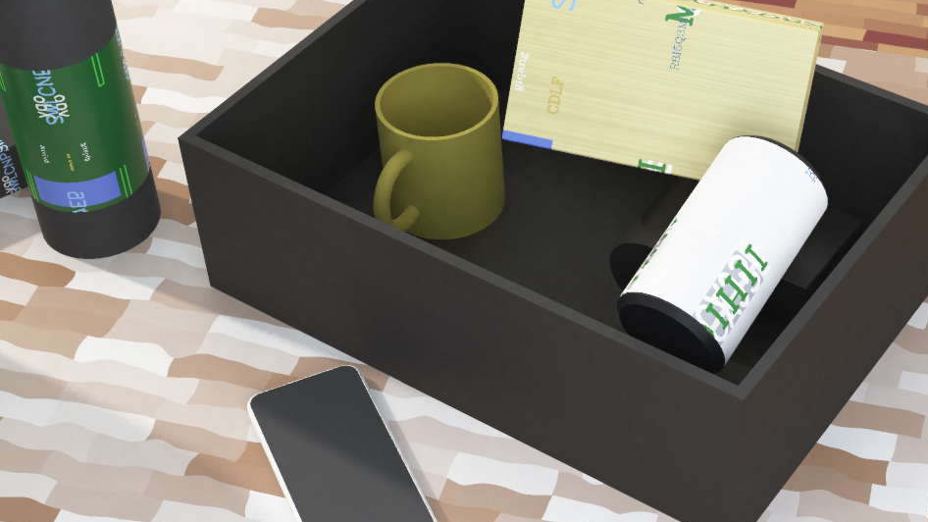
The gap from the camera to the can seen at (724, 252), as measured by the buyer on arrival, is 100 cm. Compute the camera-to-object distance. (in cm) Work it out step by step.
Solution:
Depth = 100.0 cm (your figure)
So the depth is 100.0 cm.
